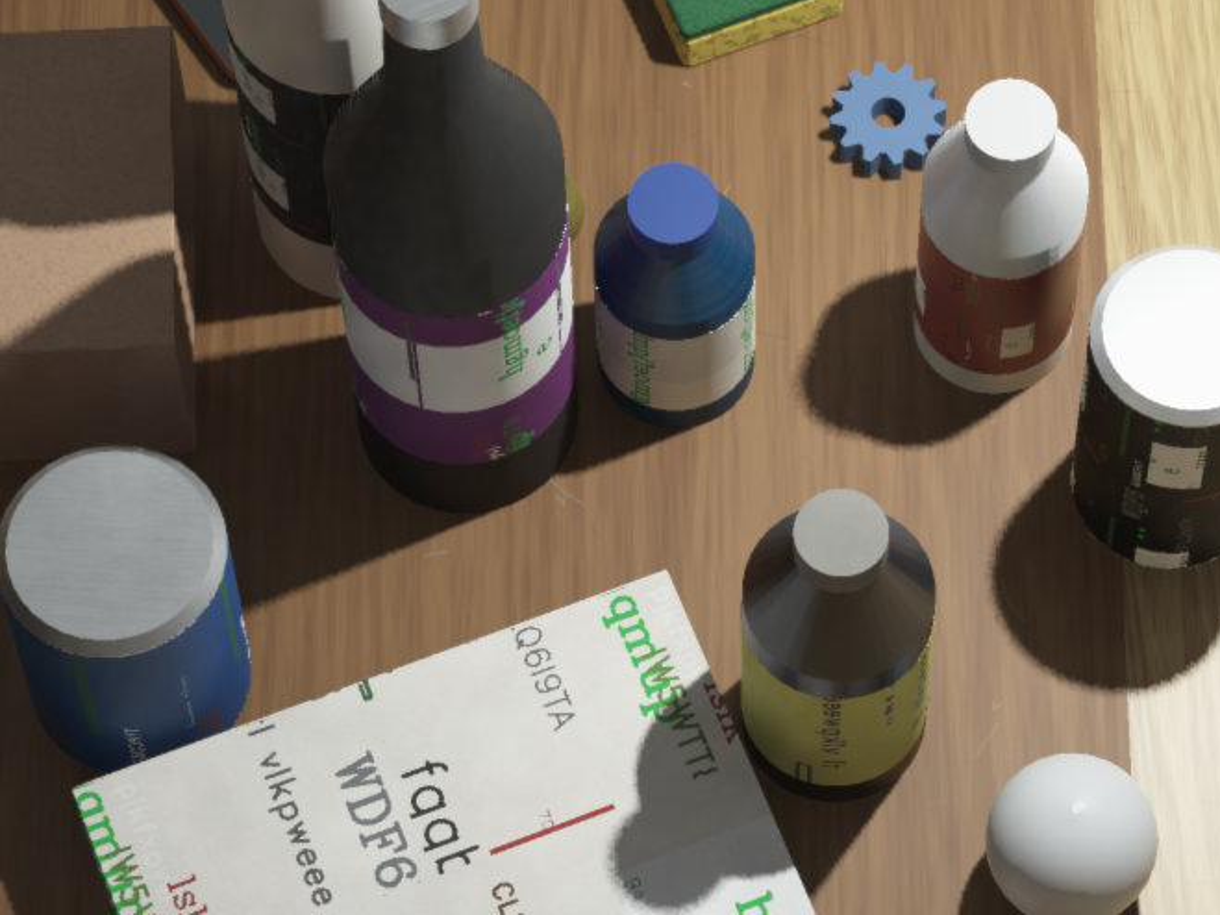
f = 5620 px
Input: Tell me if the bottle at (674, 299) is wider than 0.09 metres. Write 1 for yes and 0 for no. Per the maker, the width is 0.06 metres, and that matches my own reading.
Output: 0
